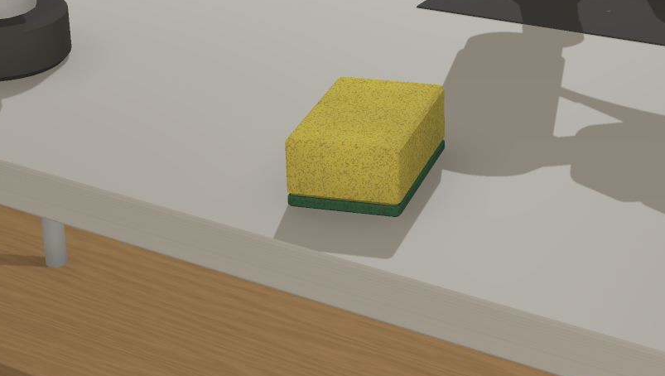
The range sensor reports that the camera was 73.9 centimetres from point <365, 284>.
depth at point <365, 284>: 73.9 centimetres
